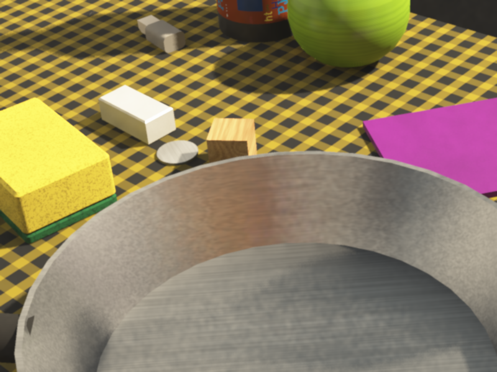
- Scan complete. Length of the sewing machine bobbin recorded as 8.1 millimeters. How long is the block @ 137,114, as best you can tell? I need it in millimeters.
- 53 millimeters.
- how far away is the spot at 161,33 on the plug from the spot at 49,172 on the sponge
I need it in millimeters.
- It comes to 211 millimeters.
